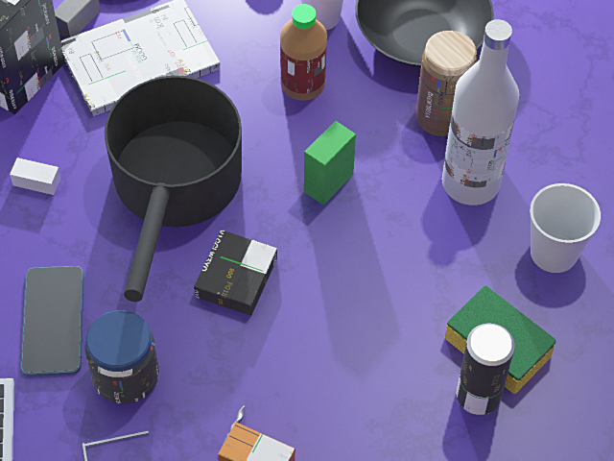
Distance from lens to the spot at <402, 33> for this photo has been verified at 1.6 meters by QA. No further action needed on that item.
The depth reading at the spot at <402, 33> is 1.6 meters.
